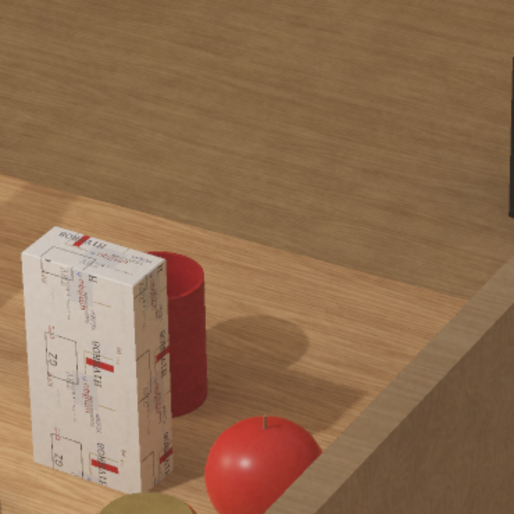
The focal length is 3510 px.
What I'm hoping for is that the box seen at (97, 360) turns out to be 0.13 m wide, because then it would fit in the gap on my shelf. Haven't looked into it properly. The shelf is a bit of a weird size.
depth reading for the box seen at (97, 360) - 2.32 m
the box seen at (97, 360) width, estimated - 0.1 m
